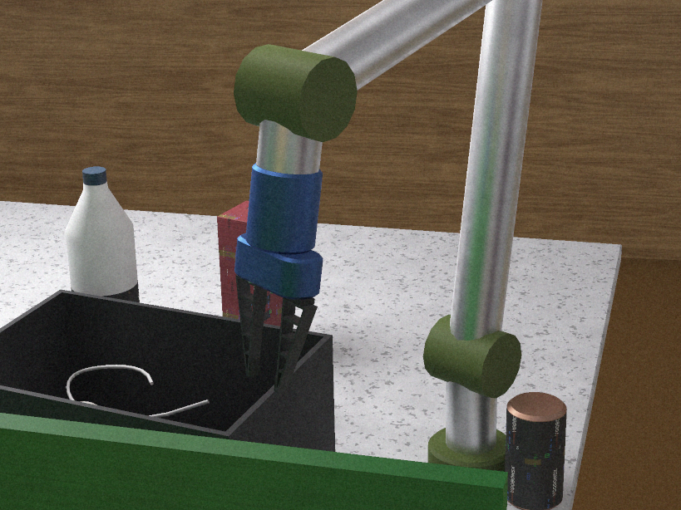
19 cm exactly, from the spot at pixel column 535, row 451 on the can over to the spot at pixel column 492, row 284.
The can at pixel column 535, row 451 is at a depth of 154 cm.
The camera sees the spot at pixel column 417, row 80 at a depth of 407 cm.
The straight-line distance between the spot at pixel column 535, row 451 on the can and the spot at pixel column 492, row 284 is 19 cm.
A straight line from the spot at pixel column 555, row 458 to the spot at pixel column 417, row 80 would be 263 cm long.
